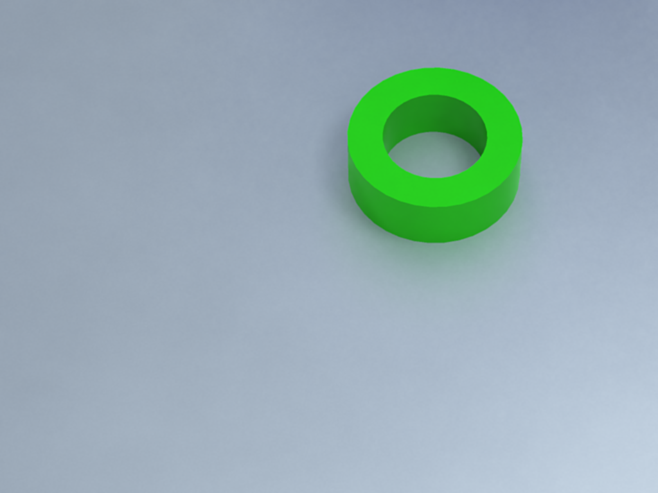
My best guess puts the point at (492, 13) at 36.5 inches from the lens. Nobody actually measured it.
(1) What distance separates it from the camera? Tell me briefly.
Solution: Around 31.1 inches.
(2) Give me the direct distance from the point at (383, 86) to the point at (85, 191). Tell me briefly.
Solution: roughly 3.9 inches
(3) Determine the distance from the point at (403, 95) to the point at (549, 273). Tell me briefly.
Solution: I'd say 2.8 inches.
